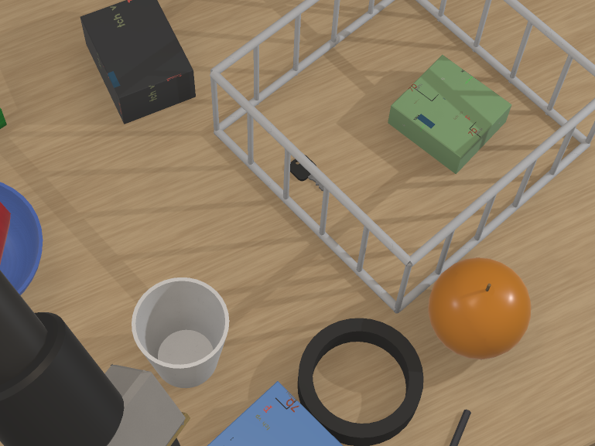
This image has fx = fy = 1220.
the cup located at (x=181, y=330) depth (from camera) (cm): 100
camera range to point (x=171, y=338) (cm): 99
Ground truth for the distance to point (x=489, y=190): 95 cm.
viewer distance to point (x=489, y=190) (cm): 95
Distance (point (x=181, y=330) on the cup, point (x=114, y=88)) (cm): 22
